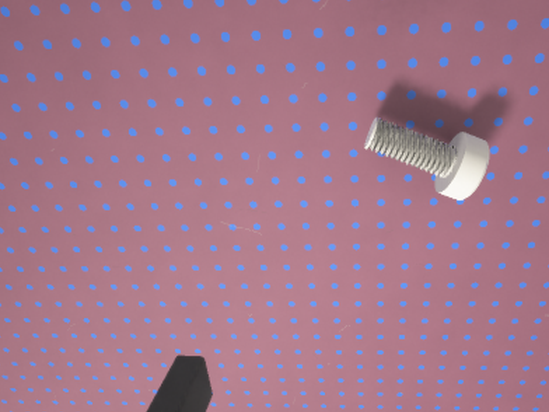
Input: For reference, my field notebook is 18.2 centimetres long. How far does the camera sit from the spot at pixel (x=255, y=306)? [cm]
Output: 26.4
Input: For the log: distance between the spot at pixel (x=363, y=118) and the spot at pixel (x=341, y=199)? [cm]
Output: 4.6
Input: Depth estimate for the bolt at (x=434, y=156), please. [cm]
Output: 17.5
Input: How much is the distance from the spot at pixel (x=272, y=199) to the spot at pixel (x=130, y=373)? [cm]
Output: 18.7
